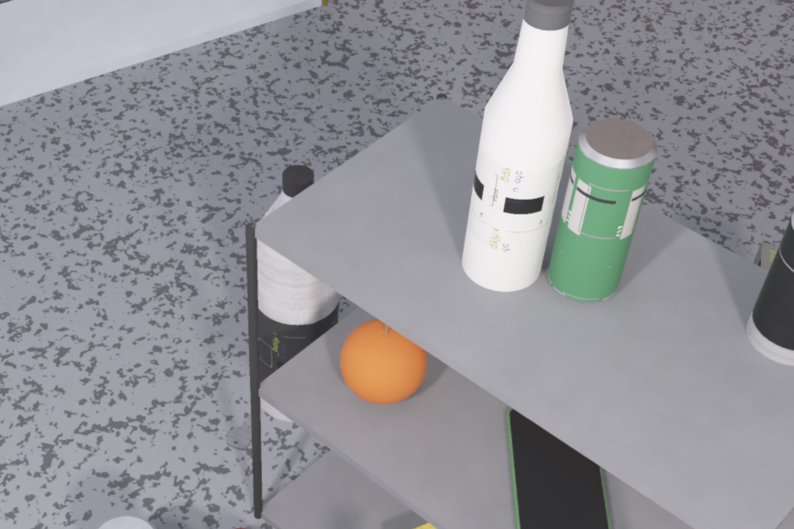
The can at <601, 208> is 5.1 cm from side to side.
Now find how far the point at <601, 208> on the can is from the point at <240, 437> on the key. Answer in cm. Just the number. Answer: 58.5
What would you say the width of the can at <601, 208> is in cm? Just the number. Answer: 5.1
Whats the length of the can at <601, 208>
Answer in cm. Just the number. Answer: 13.8
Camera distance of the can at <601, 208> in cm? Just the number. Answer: 83.5
